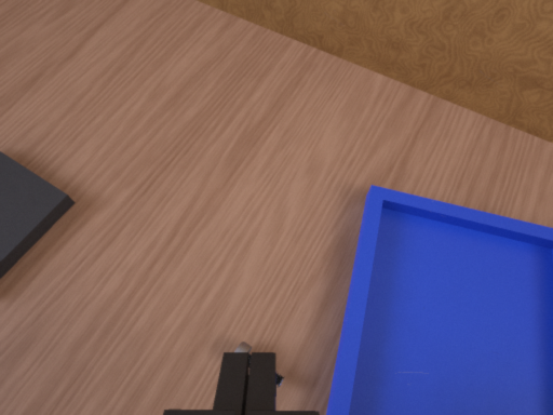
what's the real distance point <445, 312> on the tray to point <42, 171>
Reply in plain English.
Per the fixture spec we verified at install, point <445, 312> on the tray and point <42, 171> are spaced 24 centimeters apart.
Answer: 24 centimeters, as you mentioned.
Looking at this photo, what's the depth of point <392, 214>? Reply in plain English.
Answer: It's 21.9 centimeters away.
